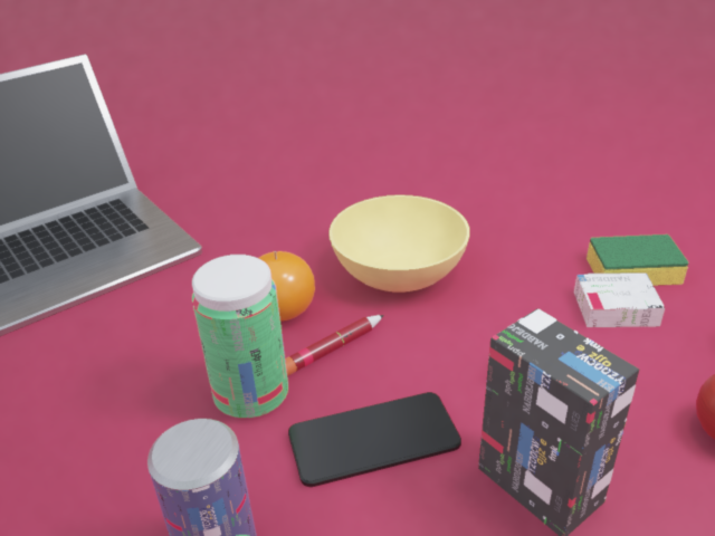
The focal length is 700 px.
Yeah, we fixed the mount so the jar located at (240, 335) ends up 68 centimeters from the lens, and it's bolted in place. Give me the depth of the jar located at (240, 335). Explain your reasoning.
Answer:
Distance from the camera ≈ 68.0 cm (from the question)
No estimate is needed, so the answer is 68.0 cm.
